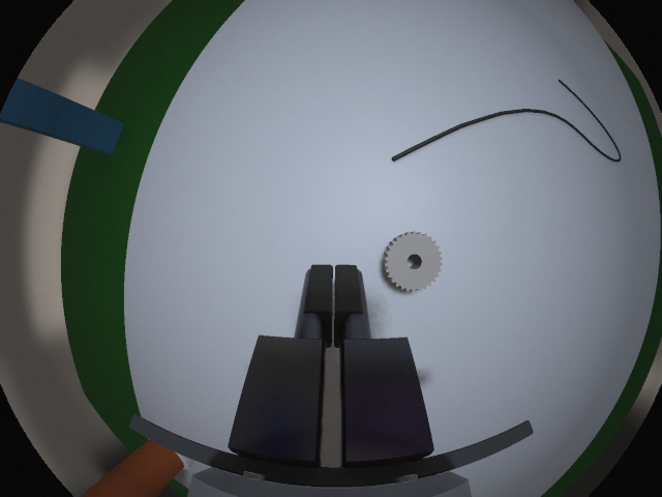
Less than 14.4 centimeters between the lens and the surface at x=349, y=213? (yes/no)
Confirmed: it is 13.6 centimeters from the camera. yes
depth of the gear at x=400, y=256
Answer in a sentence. That's 11.3 centimeters.
